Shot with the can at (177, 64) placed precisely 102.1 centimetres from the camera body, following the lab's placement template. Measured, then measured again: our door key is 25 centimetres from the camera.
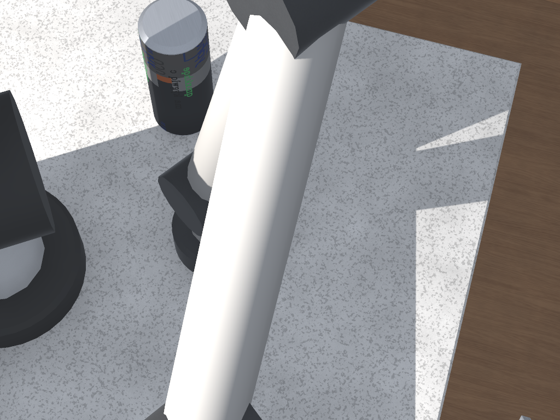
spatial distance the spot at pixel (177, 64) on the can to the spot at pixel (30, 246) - 21.7 centimetres
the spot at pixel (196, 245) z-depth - 105.1 centimetres
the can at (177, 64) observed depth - 102.1 centimetres
